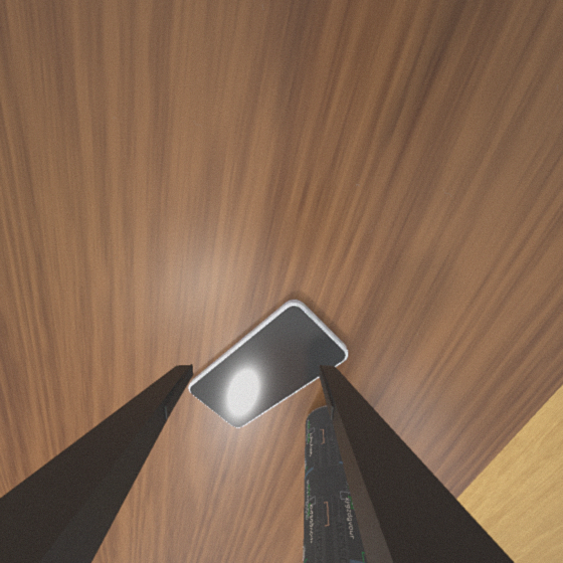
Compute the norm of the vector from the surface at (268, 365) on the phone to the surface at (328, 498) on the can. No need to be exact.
About 10cm.

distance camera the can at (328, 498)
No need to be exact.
About 16cm.

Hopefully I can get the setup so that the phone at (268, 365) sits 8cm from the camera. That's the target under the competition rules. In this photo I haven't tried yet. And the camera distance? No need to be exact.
About 21cm.

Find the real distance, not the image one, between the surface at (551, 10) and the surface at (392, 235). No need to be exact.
About 13cm.

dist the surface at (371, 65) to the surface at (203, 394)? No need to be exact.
About 28cm.

